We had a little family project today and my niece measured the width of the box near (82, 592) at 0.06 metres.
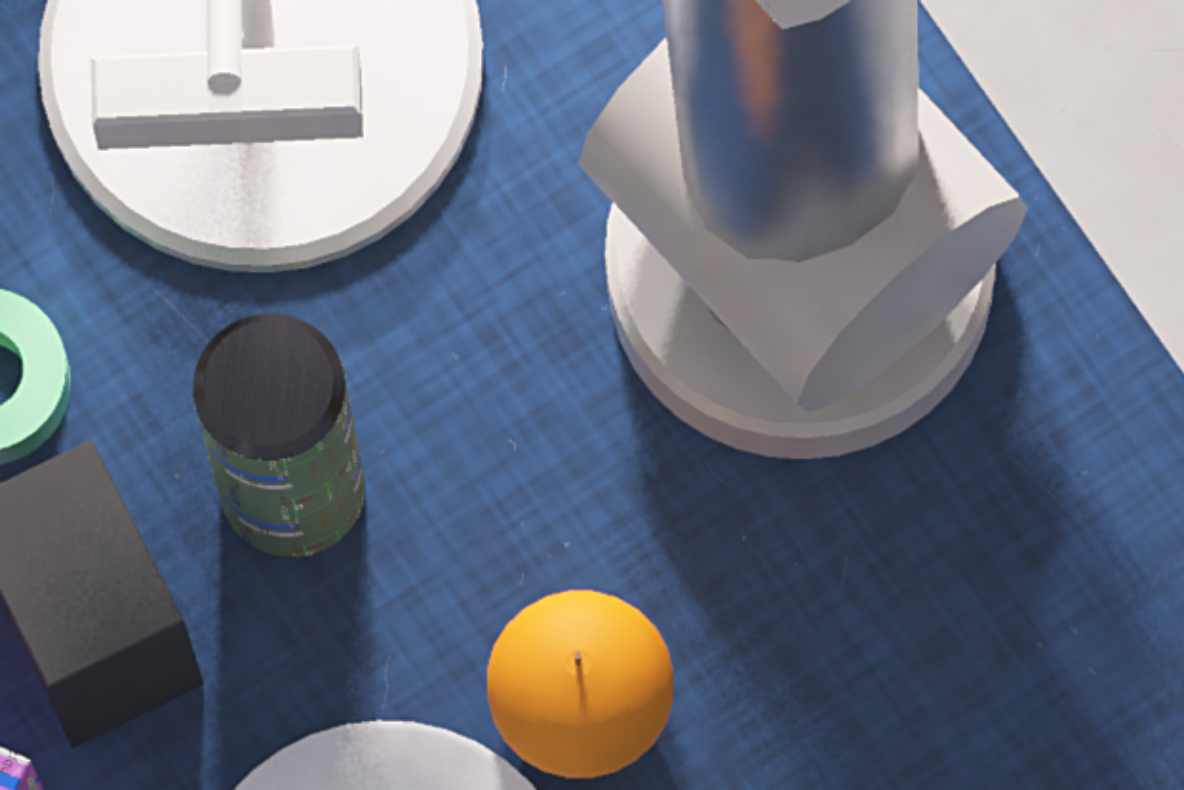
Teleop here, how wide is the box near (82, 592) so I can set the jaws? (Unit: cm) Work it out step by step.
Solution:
Physical size ≈ 6.0 cm (your figure)
No estimate is needed, so the answer is 6.0 cm.
